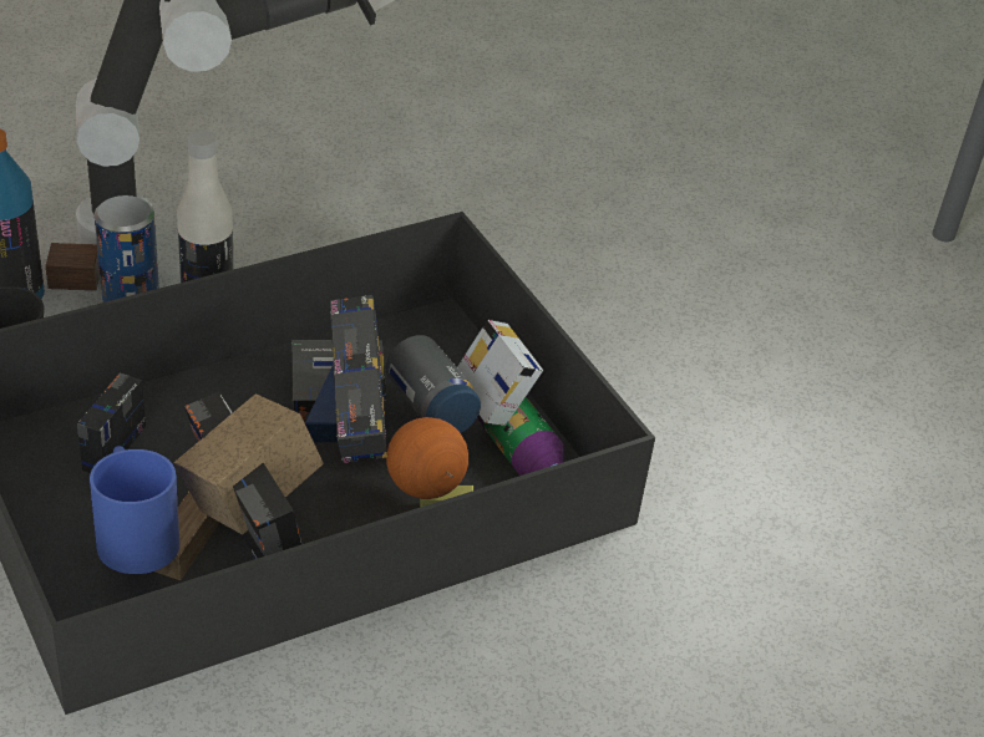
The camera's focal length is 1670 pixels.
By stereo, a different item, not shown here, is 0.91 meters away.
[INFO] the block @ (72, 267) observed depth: 1.91 meters
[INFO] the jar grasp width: 0.06 meters
